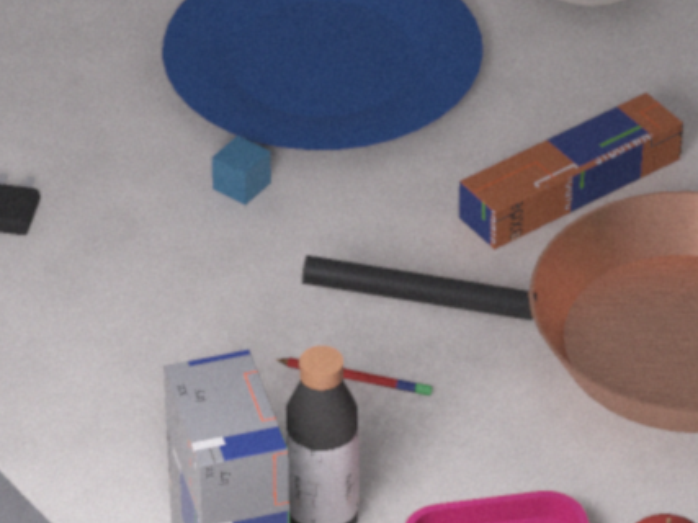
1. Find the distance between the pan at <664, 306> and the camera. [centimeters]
280
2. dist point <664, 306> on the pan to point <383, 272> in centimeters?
22
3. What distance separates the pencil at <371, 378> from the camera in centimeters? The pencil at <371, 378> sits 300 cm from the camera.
300
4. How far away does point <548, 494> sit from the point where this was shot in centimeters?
288
